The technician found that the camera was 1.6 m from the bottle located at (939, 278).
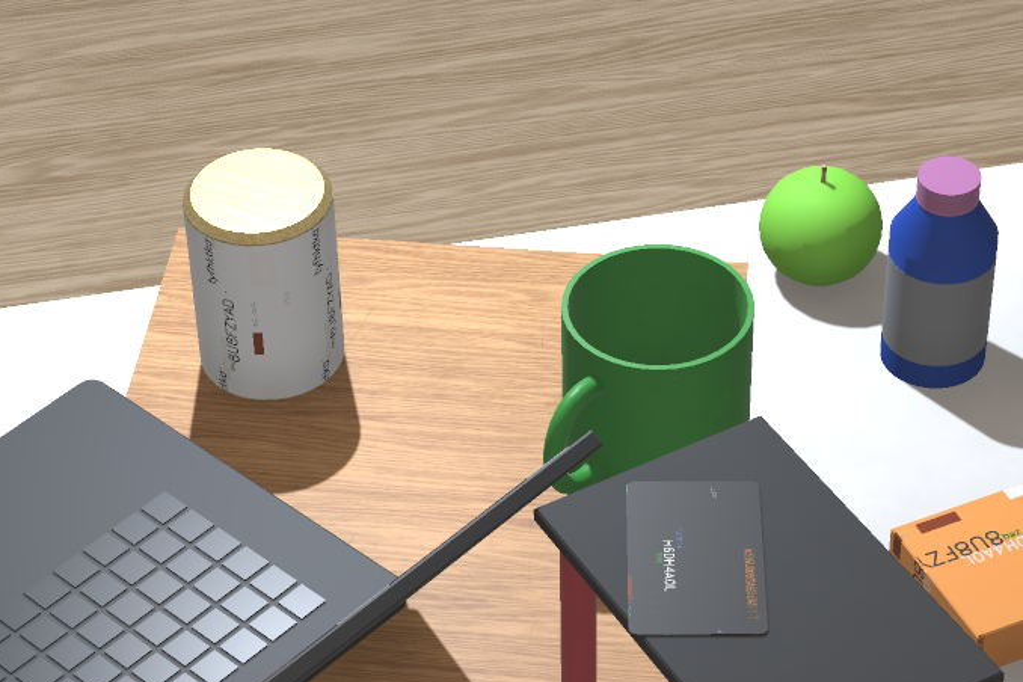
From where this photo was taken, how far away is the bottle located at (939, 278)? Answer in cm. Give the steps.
Distance ≈ 160.0 cm, as given
There's nothing to calculate: the depth is 160.0 cm.
